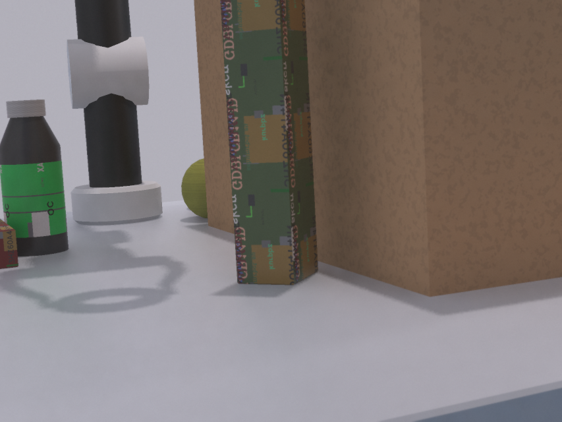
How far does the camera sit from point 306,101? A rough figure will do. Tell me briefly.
The depth is 0.6 m.

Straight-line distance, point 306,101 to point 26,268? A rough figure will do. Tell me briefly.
That's roughly 0.25 m.

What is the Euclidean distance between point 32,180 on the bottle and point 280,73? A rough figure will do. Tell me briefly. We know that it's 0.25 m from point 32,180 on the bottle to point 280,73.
The answer is 0.25 m.

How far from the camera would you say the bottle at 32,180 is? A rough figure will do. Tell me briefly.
0.68 m from the camera.

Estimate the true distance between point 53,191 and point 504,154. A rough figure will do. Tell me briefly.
It comes to 0.35 m.

